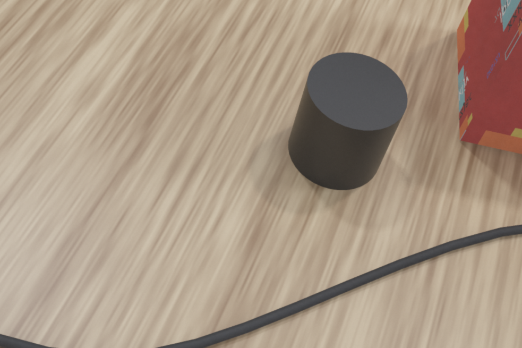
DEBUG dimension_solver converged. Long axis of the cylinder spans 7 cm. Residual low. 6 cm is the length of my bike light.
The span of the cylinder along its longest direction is 7 cm.
